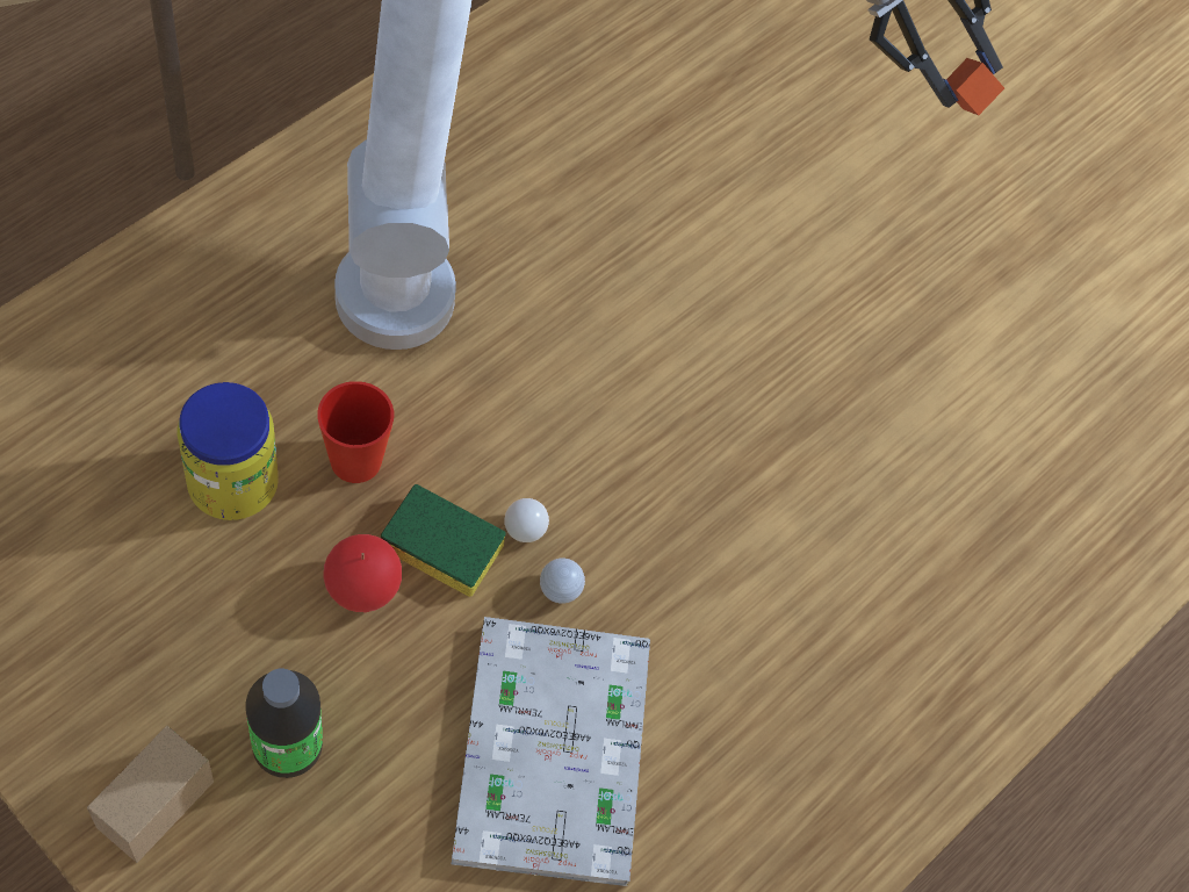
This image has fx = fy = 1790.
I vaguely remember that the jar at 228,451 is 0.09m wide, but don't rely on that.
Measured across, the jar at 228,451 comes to 0.08m.
